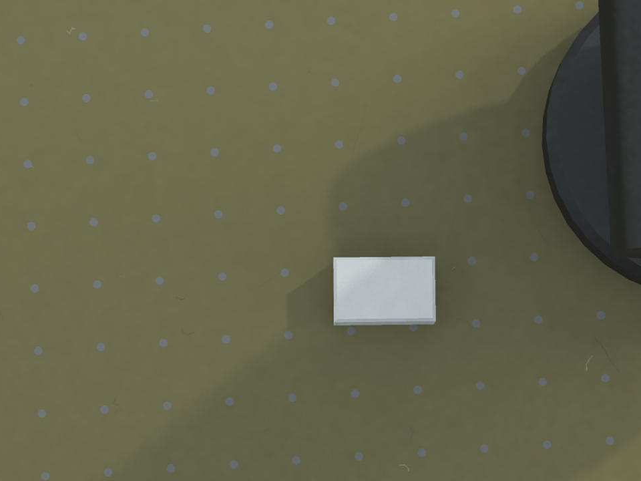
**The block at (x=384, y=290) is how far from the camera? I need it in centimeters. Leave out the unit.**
137

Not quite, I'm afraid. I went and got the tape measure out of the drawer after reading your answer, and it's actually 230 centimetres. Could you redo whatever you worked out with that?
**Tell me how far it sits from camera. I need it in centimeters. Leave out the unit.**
230

